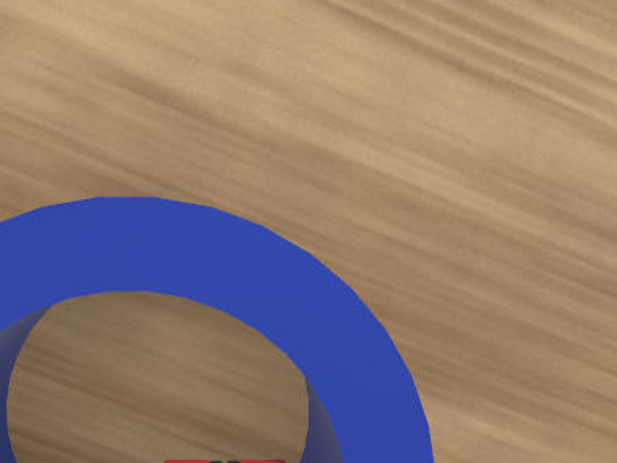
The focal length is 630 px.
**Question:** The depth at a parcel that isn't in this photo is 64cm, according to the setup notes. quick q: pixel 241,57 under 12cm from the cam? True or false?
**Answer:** false

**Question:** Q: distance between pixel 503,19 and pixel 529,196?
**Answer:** approx 4cm

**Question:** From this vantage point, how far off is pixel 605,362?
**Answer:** 17cm, roughly.

